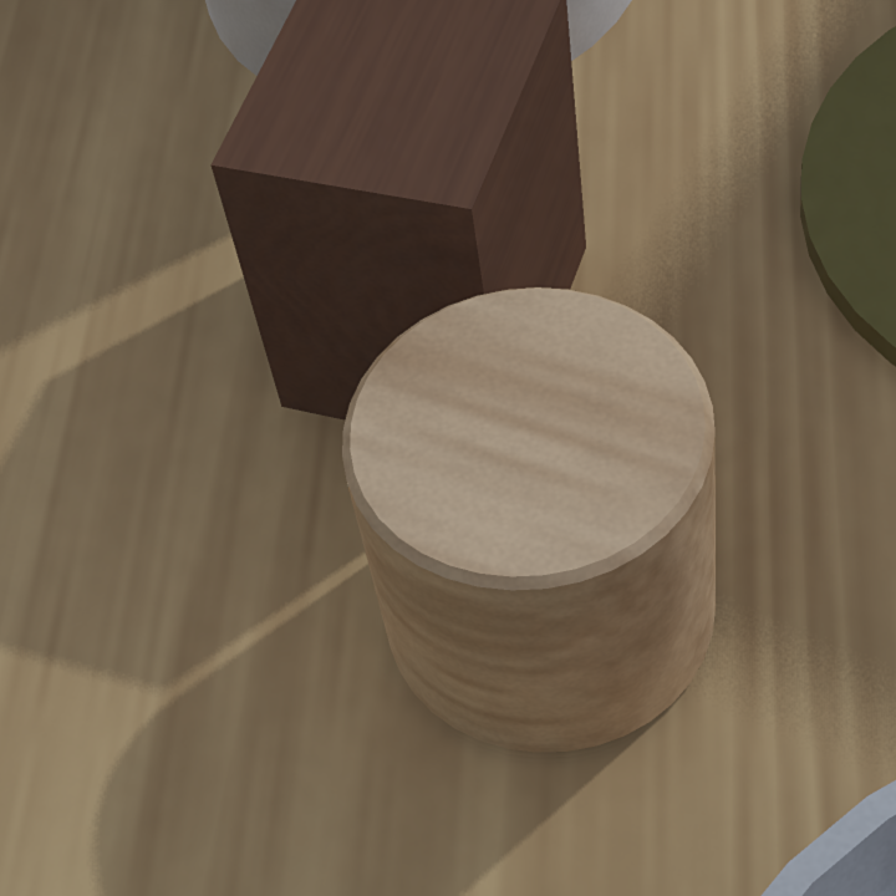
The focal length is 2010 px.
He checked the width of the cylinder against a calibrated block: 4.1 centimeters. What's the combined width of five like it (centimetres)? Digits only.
20.5
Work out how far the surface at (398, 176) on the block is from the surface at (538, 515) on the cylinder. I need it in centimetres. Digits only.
4.7
